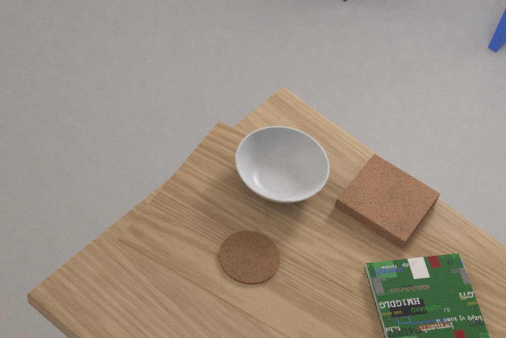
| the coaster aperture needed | 0.09 m |
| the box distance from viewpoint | 1.58 m |
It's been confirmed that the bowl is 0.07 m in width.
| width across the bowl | 0.07 m |
